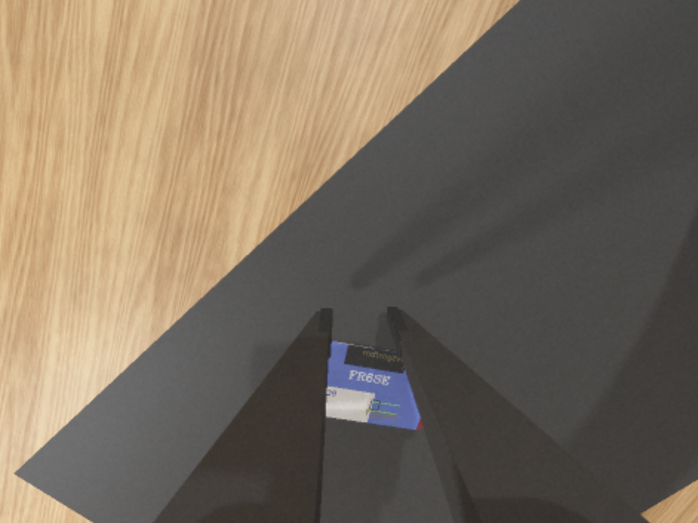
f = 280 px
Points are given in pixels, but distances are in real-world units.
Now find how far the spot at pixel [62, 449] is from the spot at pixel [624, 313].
36.7 cm
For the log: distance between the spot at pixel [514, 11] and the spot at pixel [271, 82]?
12 cm
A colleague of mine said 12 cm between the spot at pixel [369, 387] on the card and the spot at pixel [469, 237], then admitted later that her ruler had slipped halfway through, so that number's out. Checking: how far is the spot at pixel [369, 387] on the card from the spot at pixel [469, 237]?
11 cm
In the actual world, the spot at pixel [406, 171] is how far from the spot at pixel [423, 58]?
5.3 cm
